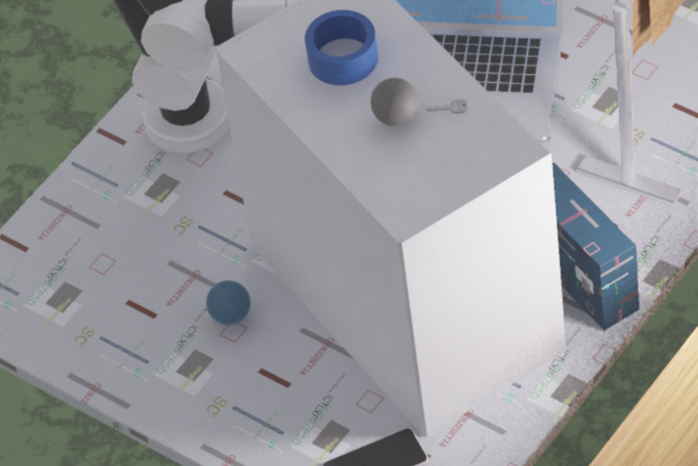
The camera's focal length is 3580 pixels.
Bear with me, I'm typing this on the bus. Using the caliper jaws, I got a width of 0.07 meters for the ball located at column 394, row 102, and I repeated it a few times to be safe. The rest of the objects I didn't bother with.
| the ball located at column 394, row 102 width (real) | 0.07 meters. |
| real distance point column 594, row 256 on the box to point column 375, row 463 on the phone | 0.46 meters. |
